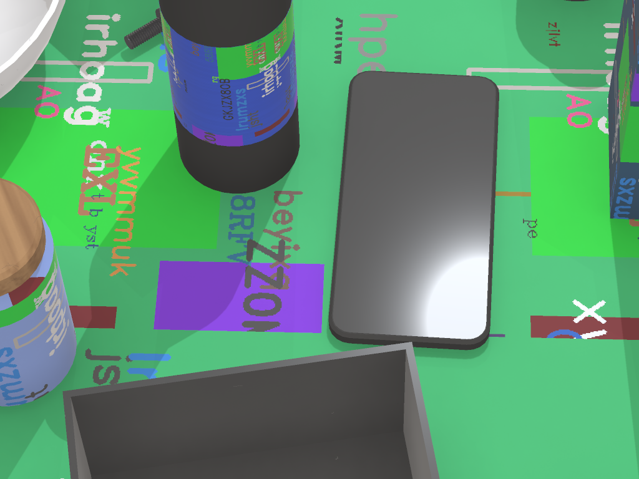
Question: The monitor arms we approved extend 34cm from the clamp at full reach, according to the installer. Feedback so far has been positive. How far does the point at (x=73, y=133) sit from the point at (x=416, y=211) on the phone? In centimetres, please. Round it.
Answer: ~18cm

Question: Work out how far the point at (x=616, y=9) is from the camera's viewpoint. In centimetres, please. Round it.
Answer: ~105cm

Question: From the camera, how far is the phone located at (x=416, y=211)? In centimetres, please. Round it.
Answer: ~98cm

